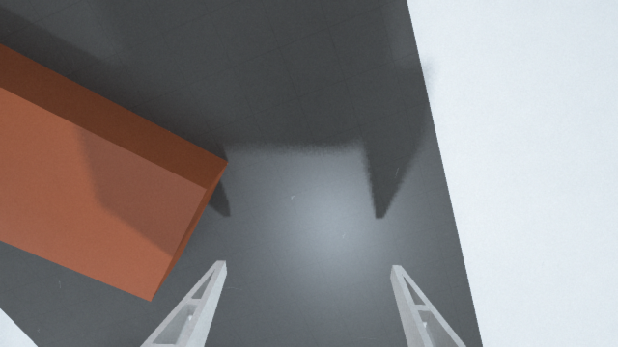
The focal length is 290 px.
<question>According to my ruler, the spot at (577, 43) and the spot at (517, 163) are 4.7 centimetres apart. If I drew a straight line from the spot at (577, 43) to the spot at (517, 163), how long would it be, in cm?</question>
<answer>4.7 cm.</answer>
